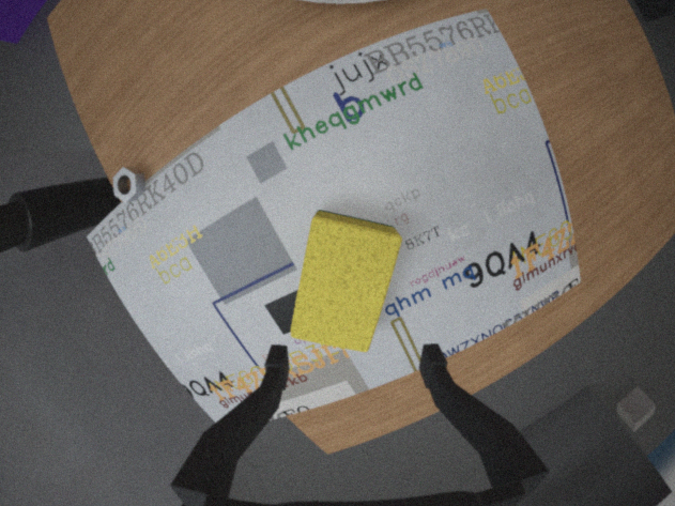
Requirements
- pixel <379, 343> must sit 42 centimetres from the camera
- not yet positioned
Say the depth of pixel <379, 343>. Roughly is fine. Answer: Approximately 30 centimetres
